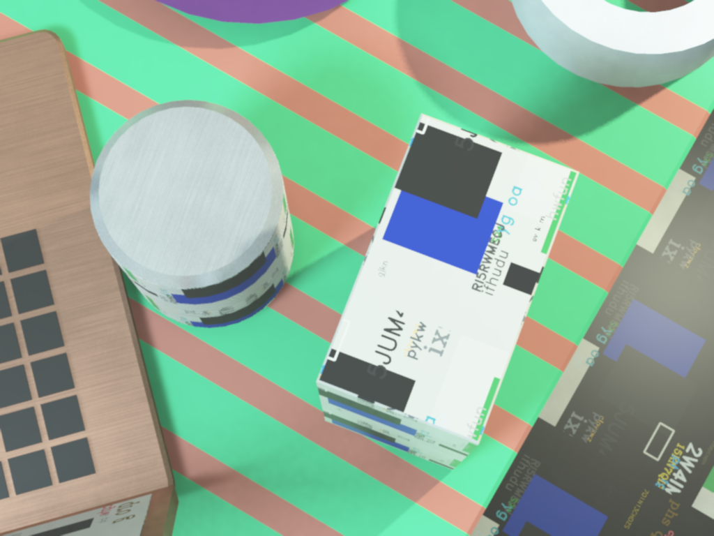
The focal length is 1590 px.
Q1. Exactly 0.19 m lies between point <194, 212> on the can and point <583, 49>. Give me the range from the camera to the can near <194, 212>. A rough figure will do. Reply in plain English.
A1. The depth is 0.57 m.

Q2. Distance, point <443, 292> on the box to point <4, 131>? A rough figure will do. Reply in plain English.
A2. It comes to 0.24 m.

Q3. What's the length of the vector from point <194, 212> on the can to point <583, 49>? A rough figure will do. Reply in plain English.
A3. I get 0.19 m.

